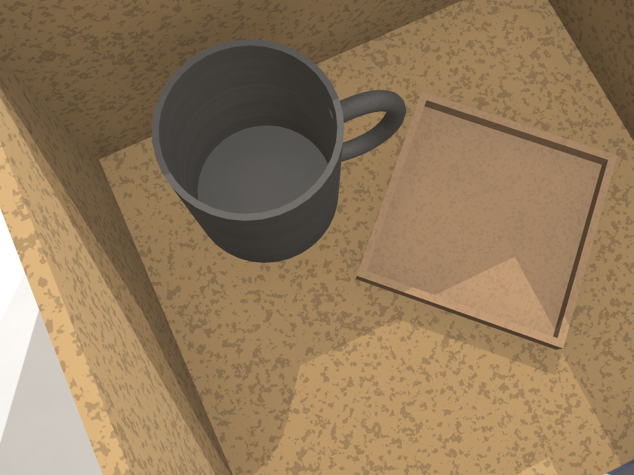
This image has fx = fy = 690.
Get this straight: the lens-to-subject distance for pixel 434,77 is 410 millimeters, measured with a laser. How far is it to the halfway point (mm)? 205 millimeters
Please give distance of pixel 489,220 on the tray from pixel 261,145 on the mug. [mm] ~137 millimeters
